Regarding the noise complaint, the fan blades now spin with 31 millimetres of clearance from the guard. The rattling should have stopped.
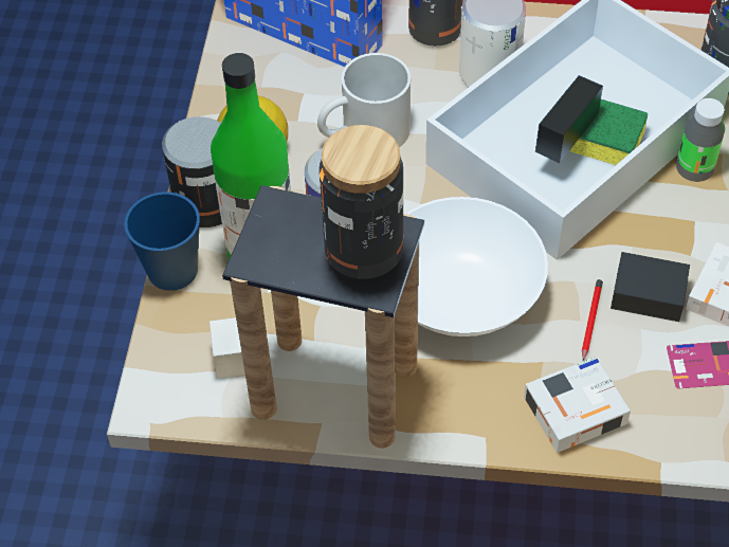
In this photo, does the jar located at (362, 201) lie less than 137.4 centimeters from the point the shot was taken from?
Yes
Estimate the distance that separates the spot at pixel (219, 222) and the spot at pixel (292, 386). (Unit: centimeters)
22.9 centimeters
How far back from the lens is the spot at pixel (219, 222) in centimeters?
160.4 centimeters
